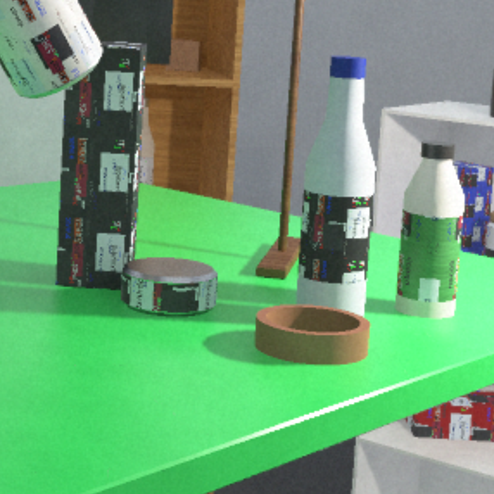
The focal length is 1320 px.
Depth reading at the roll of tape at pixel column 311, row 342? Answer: 102.4cm
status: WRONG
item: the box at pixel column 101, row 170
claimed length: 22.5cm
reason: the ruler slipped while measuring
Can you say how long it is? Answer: 22.6cm
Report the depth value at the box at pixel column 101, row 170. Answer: 120.9cm
